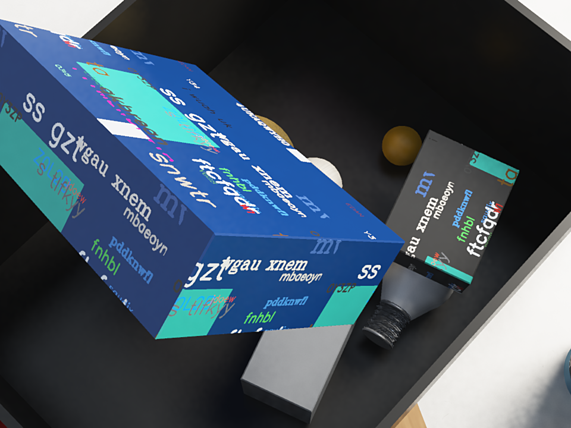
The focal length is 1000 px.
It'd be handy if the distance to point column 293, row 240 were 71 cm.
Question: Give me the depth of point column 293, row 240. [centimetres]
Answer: 47.8

